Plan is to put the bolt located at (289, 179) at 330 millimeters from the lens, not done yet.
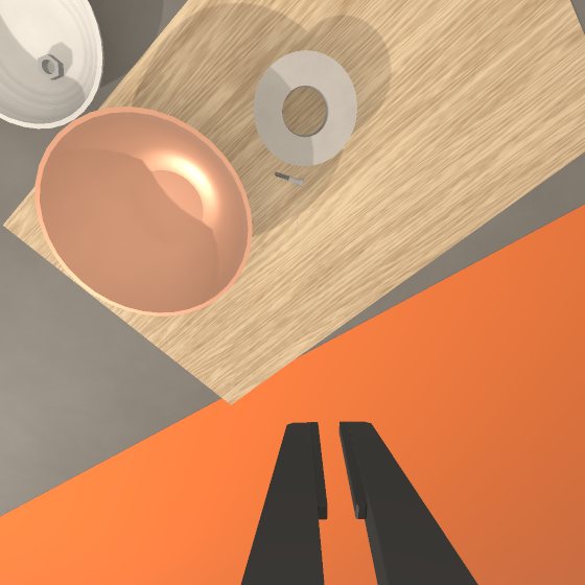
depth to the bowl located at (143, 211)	297 millimeters
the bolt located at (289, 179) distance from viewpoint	287 millimeters
